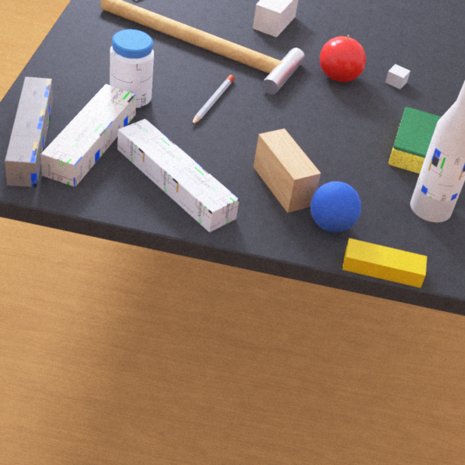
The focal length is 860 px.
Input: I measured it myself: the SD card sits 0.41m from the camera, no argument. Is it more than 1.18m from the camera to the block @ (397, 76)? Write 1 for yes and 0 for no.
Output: 1
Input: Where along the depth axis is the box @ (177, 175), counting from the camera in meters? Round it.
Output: about 1.12m
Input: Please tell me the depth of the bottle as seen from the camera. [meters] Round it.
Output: about 1.11m
